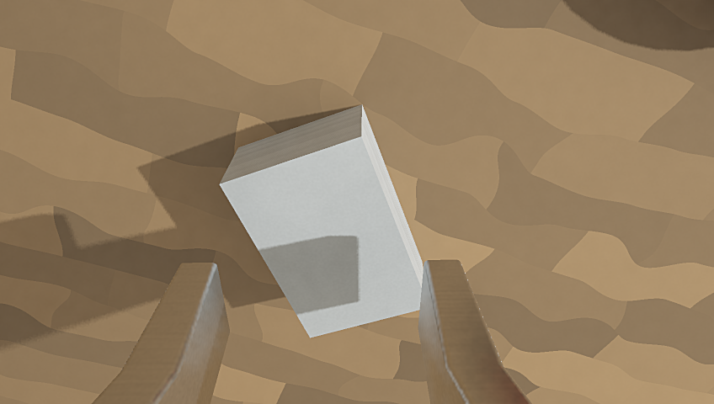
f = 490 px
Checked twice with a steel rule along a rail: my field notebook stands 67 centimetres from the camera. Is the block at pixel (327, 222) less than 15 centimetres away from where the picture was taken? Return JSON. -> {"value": true}
